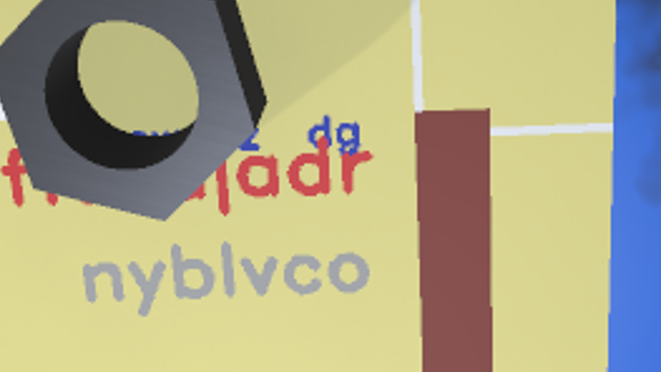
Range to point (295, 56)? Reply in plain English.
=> Around 19.6 cm.
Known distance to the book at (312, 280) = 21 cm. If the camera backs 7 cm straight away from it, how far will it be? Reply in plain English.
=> Going by the figure you gave, it's 28 cm.
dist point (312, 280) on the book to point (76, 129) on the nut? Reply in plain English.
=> It comes to 5.3 cm.
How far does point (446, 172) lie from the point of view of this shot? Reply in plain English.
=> The depth is 20.2 cm.
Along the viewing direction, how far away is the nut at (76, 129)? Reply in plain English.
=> It's 18.9 cm away.
